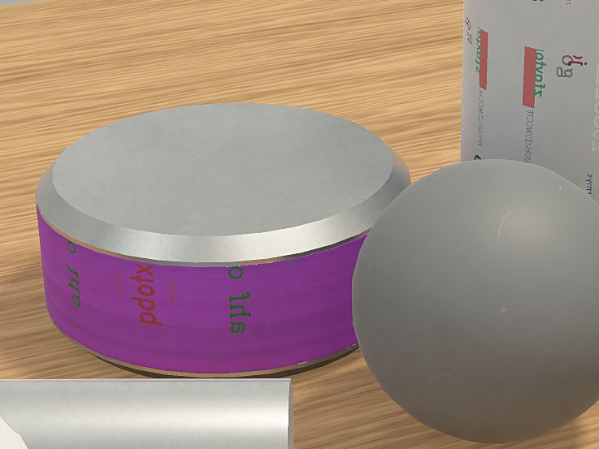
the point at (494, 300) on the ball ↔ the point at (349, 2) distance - 12 inches
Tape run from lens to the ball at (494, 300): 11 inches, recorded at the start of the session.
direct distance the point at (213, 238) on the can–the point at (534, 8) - 3 inches
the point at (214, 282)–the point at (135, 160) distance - 2 inches
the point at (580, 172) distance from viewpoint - 13 inches
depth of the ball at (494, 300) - 11 inches
